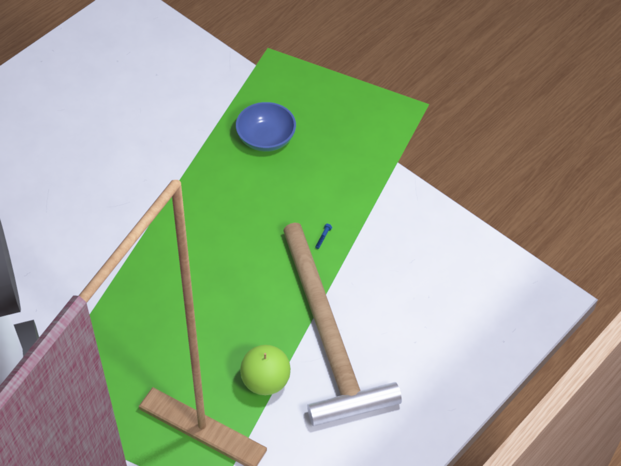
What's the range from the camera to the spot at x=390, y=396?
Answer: 1.49 m
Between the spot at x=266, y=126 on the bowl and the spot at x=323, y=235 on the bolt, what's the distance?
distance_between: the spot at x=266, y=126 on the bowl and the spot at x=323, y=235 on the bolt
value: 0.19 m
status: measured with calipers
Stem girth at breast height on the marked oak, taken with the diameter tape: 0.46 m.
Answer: 0.19 m
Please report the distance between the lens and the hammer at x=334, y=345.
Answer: 1.41 m
